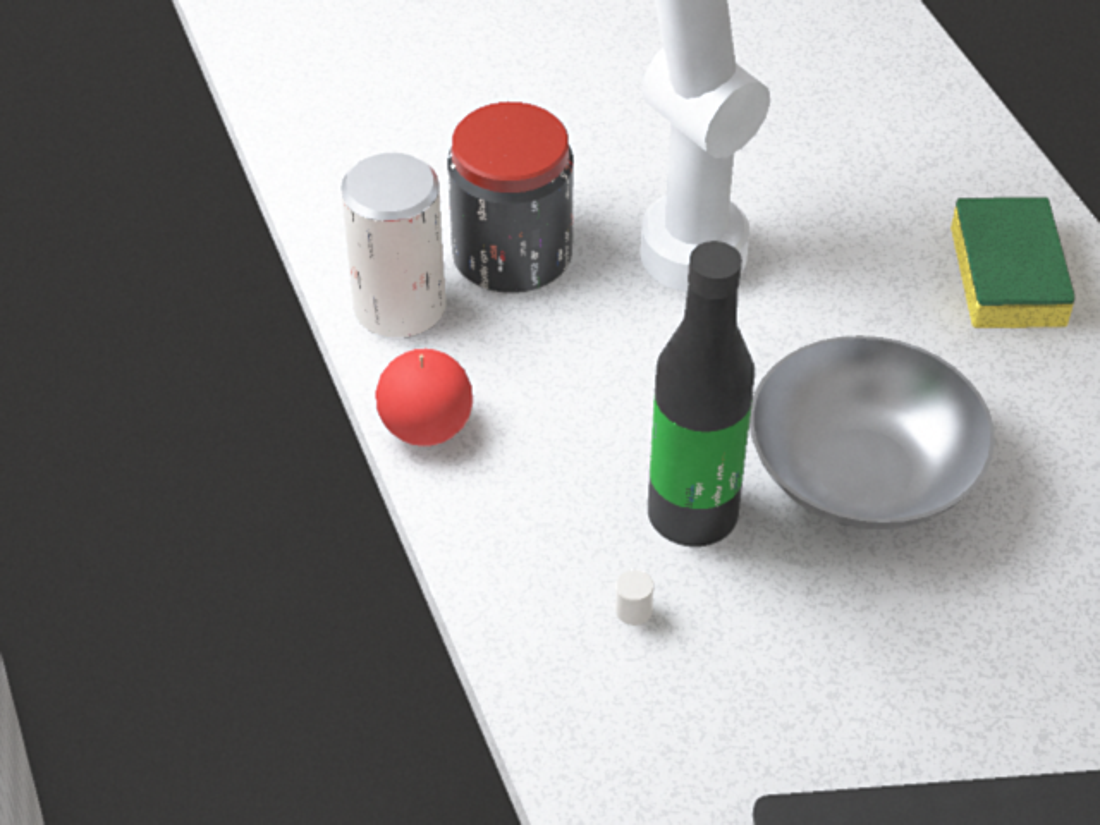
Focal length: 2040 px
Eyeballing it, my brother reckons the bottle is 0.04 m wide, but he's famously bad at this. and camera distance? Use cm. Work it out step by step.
Real size ≈ 5.8 cm
Endpoints: (655, 388), (752, 399)
Apparent size = sqrt((752 - 655)^2 + (399 - 388)^2) = 98 px
Distance = focal length * real size / apparent size = 2040 * 5.8 / 98 = 120.7 cm
